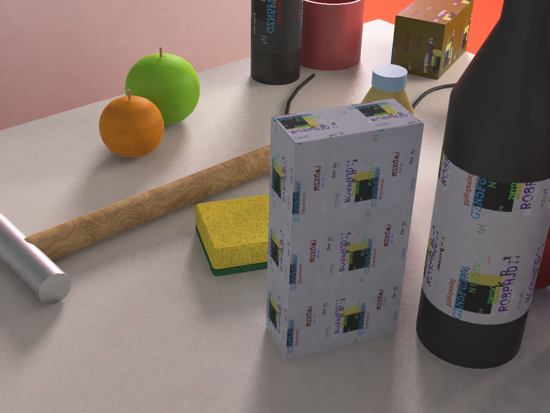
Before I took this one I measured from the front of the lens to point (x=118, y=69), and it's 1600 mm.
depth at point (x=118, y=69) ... 1600 mm
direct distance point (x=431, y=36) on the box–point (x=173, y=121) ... 451 mm
